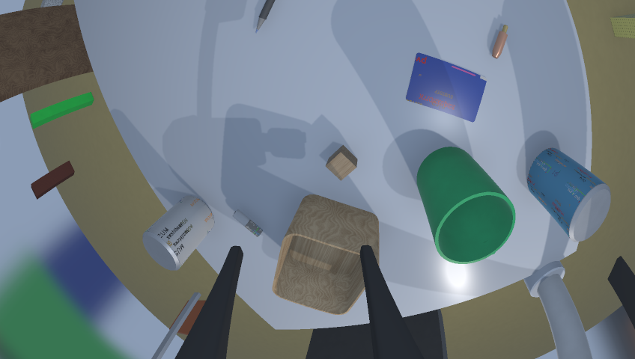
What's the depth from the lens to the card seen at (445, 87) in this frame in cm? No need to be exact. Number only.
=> 21
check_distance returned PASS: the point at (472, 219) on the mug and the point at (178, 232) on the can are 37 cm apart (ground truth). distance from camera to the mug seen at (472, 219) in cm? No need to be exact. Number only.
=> 22
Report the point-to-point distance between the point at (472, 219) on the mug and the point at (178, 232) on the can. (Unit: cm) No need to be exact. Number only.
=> 37
